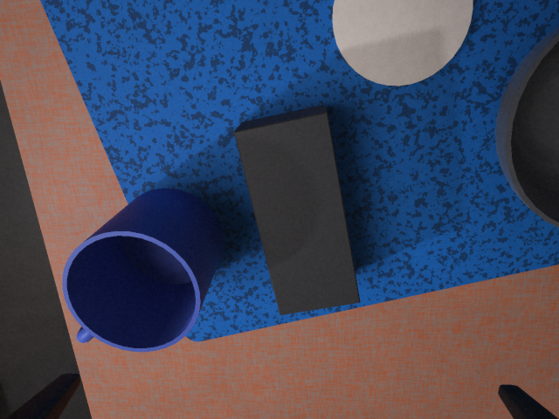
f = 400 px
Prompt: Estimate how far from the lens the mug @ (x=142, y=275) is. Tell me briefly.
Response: Roughly 13.6 inches.

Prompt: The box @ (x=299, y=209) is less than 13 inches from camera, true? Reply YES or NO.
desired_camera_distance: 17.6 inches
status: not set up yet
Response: YES

